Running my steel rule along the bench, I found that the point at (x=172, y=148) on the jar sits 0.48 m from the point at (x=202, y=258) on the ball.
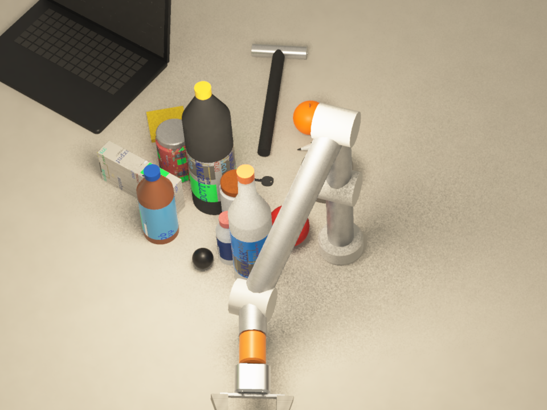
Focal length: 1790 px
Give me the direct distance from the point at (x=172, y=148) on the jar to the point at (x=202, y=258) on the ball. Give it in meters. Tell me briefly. Using the given value, 0.48 m.
